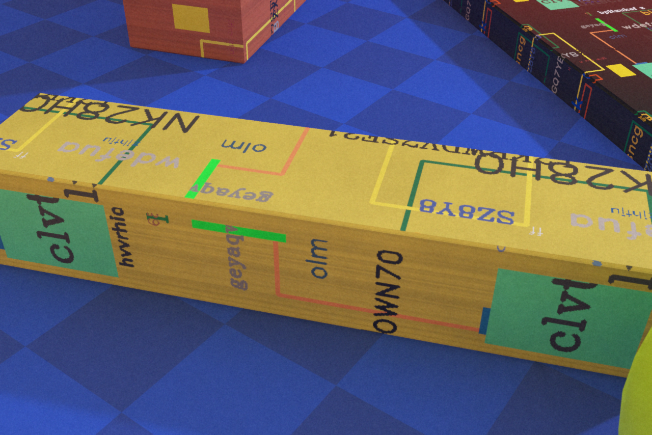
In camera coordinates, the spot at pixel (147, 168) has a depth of 8 in.
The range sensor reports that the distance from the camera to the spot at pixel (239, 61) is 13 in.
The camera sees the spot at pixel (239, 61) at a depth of 13 in.
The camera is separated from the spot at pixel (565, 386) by 7.2 in.
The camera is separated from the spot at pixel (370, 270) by 7.2 in.
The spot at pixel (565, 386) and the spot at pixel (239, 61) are 8.2 in apart.
